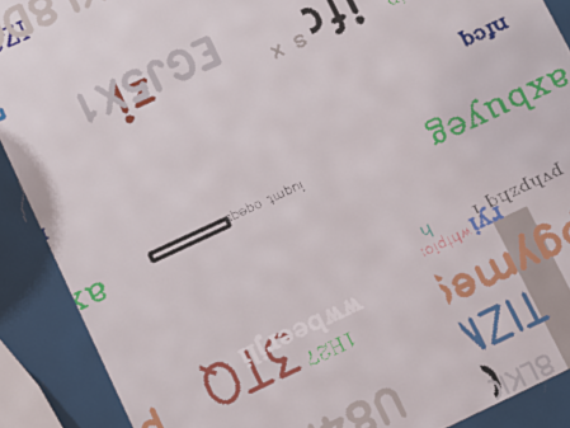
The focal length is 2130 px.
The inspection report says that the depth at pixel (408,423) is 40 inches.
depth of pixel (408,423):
40 inches
